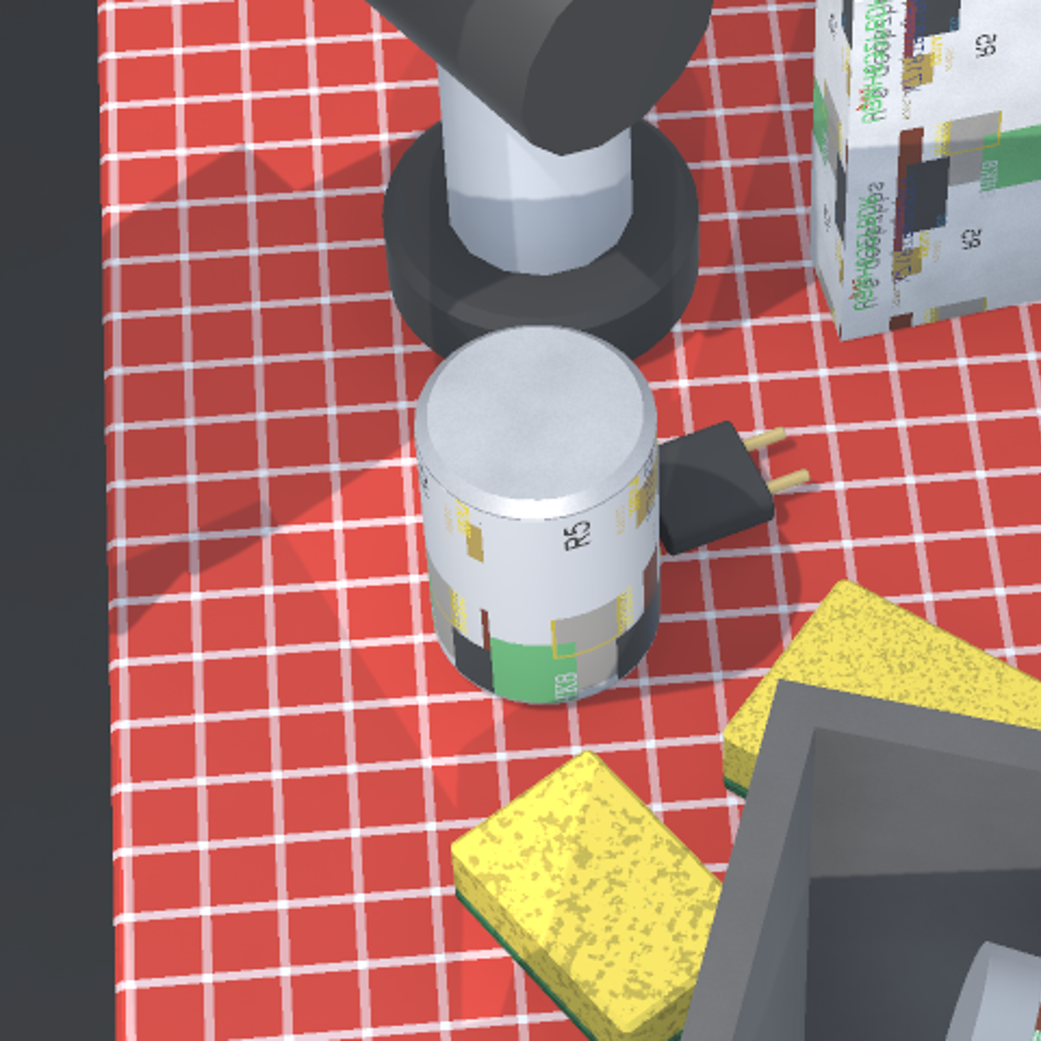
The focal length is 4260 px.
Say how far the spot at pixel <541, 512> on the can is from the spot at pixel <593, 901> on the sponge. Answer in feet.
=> 0.4 feet
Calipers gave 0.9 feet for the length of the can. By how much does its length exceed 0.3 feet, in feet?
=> 0.6 feet
